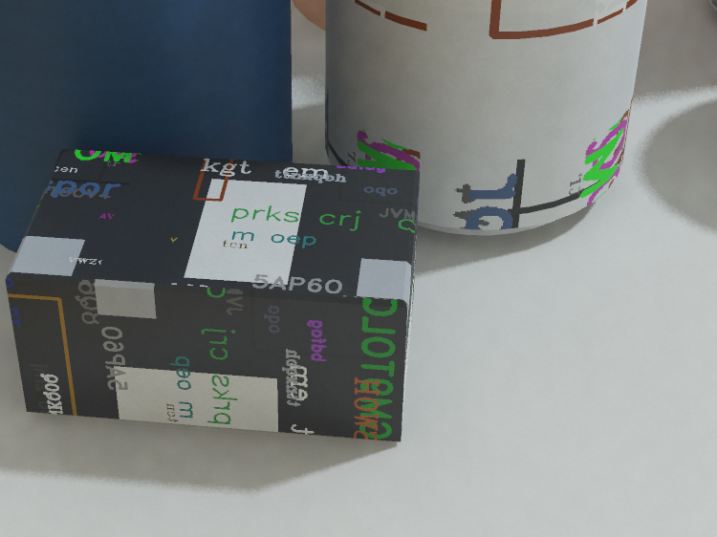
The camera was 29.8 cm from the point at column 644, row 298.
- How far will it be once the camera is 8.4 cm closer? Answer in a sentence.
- Going by the figure you gave, it's 21.4 cm.
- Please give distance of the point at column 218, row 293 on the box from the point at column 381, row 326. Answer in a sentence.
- It comes to 2.8 cm.
